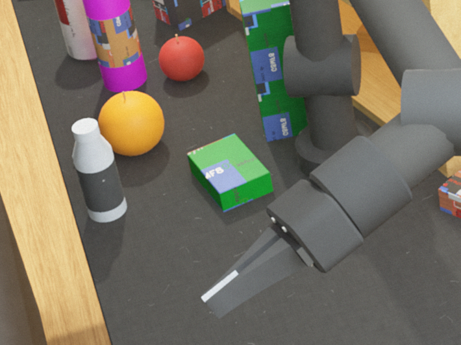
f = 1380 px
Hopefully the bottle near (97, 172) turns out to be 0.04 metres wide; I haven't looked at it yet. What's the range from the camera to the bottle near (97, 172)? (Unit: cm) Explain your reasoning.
Real size ≈ 4.5 cm
Edge pixels: (78, 175), (115, 164)
Size in the image = √((115 − 78)² + (175 − 164)²) = 39 px
Depth = focal length × real size / size in the image = 1380 × 4.5 / 39 = 159.2 cm
